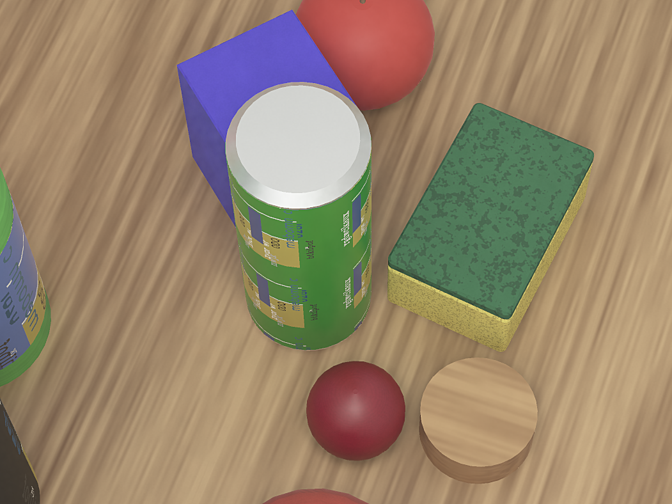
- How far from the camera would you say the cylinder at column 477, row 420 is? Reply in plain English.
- The cylinder at column 477, row 420 is at a depth of 74 cm.
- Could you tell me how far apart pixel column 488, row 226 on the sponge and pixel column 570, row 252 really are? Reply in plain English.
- The vector from pixel column 488, row 226 on the sponge to pixel column 570, row 252 has a length of 5.5 cm.
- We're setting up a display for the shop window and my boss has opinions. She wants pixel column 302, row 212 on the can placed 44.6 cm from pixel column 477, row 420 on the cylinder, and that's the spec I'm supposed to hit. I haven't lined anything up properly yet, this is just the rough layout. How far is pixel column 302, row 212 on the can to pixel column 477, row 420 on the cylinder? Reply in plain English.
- From pixel column 302, row 212 on the can to pixel column 477, row 420 on the cylinder it is 13.1 cm.
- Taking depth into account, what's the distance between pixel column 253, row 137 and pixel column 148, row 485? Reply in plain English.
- The straight-line distance between pixel column 253, row 137 and pixel column 148, row 485 is 16.6 cm.
